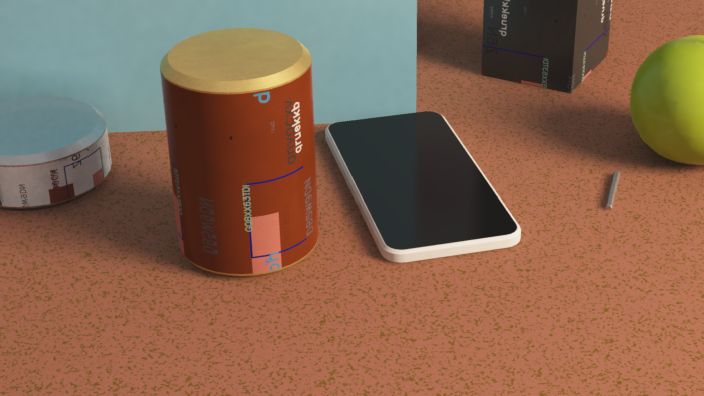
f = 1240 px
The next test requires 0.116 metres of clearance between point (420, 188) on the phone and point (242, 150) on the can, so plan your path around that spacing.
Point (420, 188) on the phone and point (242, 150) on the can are 0.137 metres apart.
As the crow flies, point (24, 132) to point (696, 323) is 0.381 metres.
